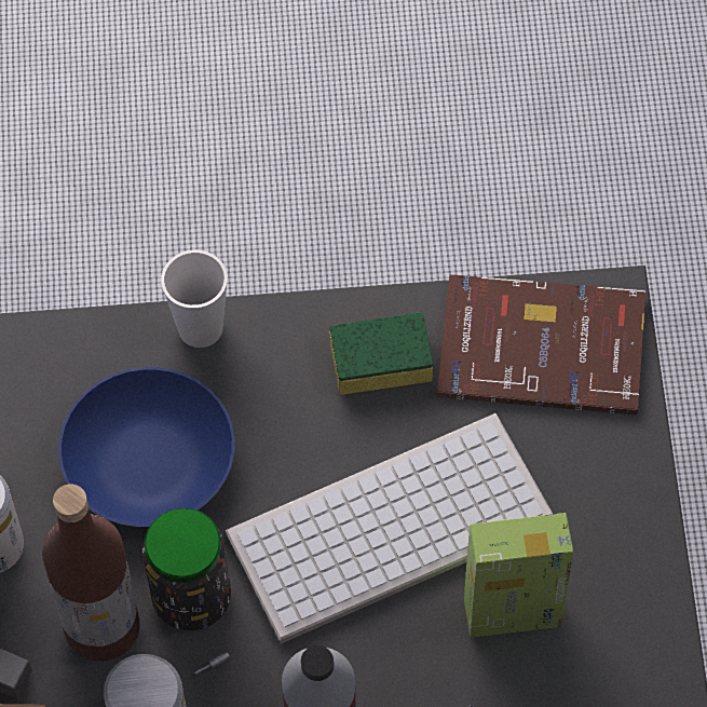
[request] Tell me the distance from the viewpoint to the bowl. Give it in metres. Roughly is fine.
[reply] 2.7
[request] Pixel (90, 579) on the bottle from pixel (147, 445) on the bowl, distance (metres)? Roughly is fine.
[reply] 0.3
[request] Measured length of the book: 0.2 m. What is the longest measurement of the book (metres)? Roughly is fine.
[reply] 0.2
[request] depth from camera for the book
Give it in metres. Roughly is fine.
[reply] 2.7
